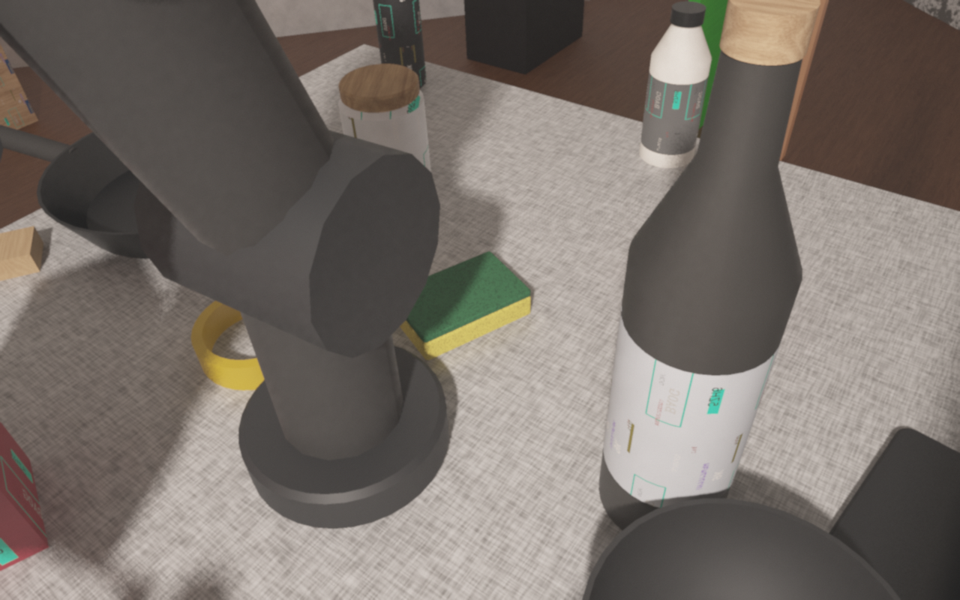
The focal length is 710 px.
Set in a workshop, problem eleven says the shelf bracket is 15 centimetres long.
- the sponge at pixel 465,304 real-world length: 9.9 centimetres
